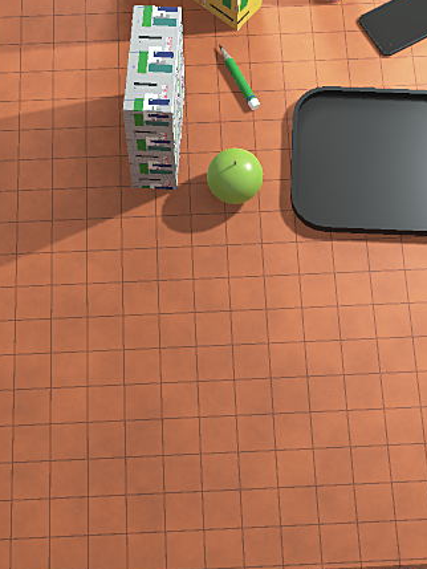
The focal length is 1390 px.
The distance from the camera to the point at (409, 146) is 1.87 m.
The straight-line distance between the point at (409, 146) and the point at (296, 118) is 0.16 m.
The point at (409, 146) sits 1.87 m from the camera.
